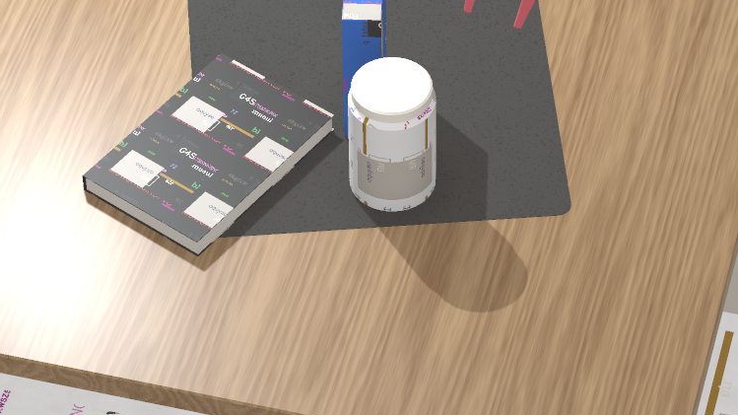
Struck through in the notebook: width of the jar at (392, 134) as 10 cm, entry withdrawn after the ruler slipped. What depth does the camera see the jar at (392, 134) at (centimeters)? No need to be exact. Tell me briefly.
Roughly 330 cm.
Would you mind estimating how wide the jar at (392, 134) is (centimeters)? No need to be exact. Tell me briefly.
About 9 cm across.
